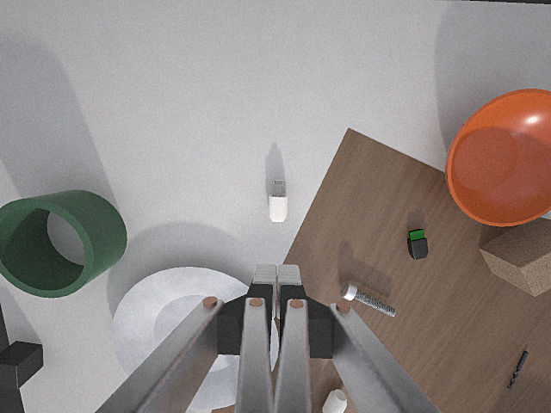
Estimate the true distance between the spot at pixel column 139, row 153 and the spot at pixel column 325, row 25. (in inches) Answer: Roughly 8.1 inches.
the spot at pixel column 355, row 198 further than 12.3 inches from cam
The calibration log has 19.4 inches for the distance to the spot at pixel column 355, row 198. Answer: Yep
